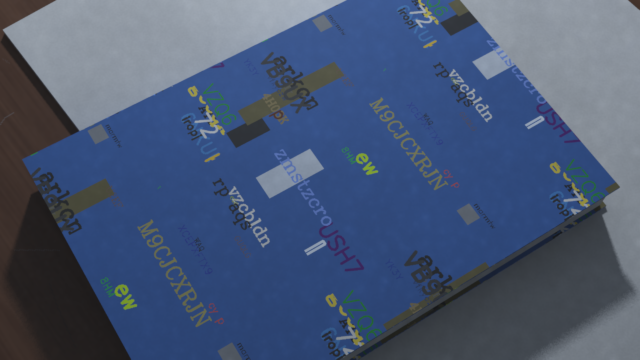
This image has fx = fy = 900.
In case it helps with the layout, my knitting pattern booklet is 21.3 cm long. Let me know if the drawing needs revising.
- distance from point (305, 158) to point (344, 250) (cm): 3.9
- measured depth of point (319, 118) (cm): 33.5
